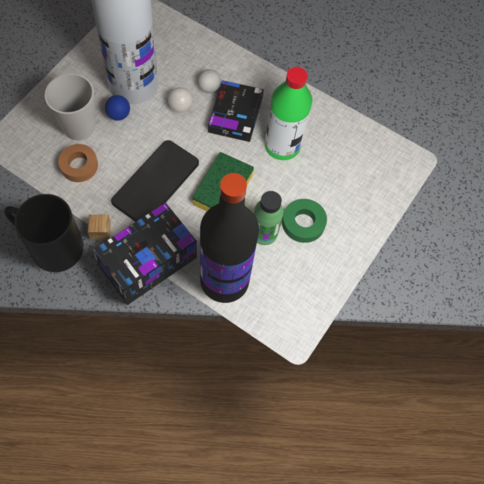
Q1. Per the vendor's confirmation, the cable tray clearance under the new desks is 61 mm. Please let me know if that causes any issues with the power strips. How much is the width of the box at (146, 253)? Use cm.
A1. 13.7 cm

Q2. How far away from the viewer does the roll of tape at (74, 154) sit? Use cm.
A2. 110.4 cm

